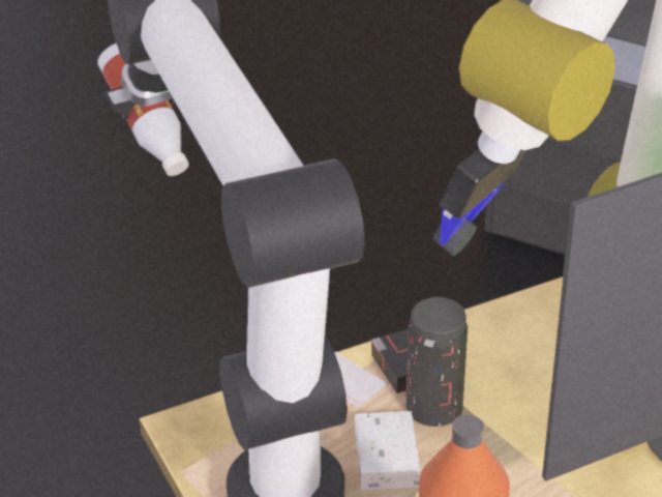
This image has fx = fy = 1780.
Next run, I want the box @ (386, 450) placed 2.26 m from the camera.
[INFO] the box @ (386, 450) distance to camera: 2.03 m
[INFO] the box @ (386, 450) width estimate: 0.07 m
